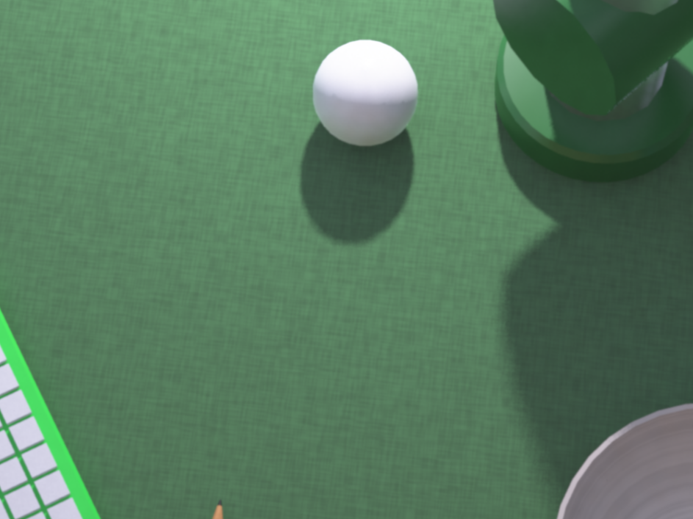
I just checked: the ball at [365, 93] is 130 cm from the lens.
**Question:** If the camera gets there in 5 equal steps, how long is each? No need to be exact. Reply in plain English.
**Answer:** It works out to 26 cm.

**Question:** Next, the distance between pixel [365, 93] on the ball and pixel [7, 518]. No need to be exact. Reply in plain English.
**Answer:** Between pixel [365, 93] on the ball and pixel [7, 518], the distance is 35 cm.

